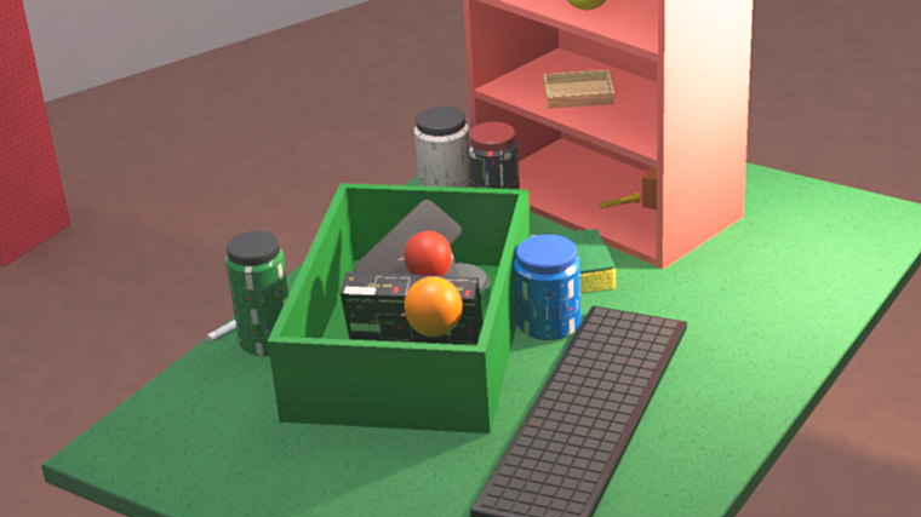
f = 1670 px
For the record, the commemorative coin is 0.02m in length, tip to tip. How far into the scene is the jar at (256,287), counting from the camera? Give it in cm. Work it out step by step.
Physical span: about 16.3 cm
Edge pixels: (250, 231), (268, 355)
Span in the image = sqrt((268 - 250)^2 + (355 - 231)^2) = 125 px
Depth = focal length * physical span / span in the image = 1670 * 16.3 / 125 = 217.8 cm
